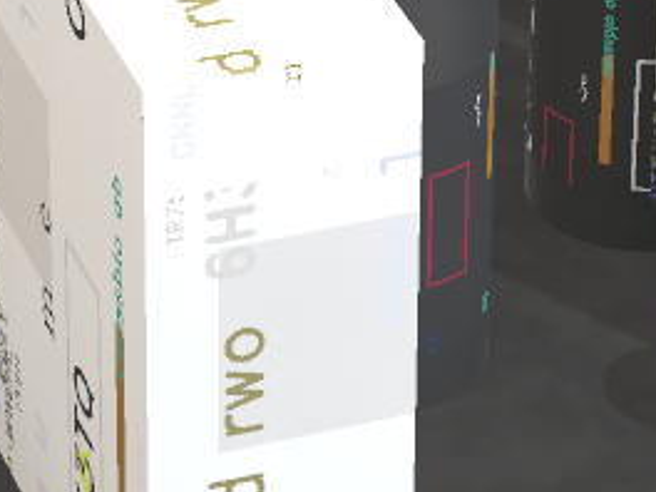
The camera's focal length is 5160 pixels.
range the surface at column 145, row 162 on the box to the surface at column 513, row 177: 11 inches
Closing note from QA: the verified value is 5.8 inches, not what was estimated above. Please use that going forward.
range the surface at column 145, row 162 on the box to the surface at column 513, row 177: 5.8 inches
